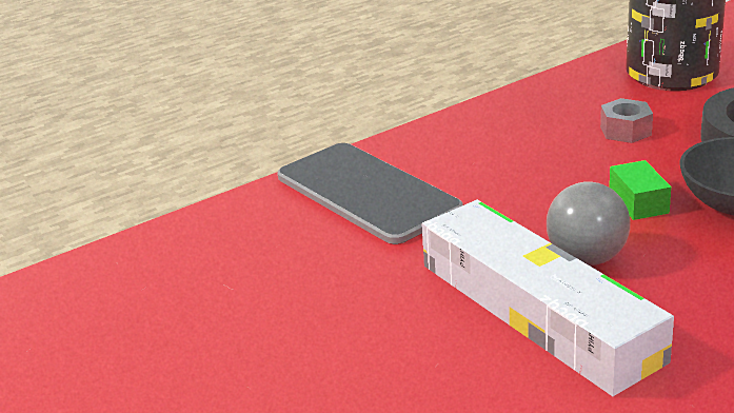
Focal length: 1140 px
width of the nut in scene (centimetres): 4
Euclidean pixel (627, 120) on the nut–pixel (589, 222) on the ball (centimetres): 21
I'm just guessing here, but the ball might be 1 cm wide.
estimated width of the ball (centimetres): 5
